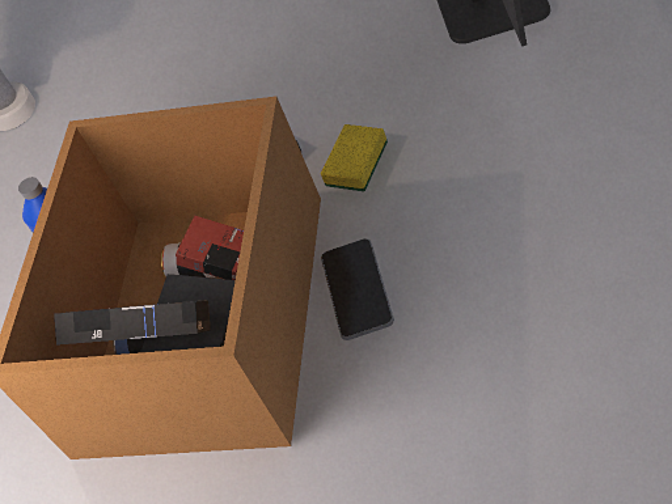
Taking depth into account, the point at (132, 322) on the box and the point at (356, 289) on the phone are 31 centimeters apart.
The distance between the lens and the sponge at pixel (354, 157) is 163 centimeters.
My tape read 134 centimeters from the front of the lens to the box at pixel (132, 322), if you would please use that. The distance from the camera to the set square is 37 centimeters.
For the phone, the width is 8 centimeters.
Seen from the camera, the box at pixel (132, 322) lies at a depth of 134 centimeters.
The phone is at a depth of 151 centimeters.
